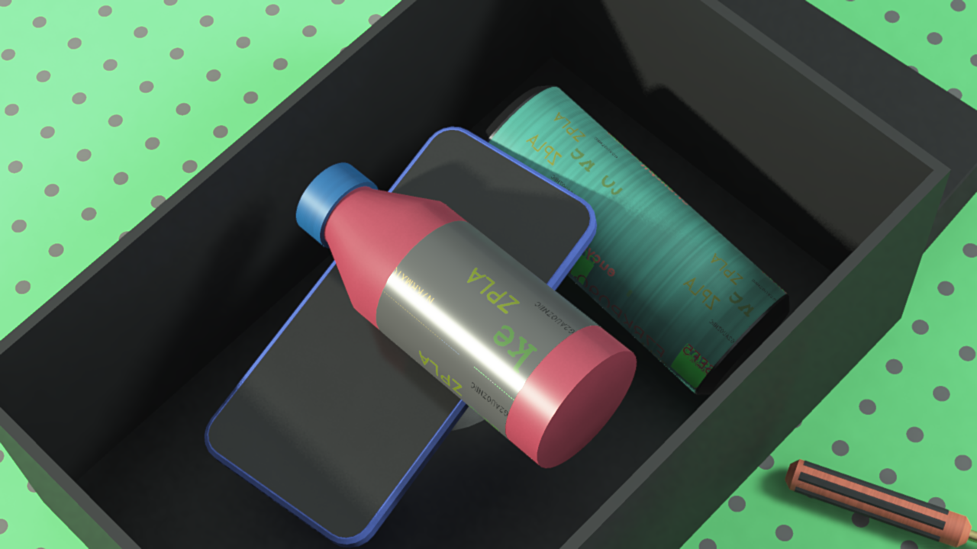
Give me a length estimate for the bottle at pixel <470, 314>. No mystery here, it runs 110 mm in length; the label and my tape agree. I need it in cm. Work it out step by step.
Actual size = 11.0 cm, as given
So the length is 11.0 cm.
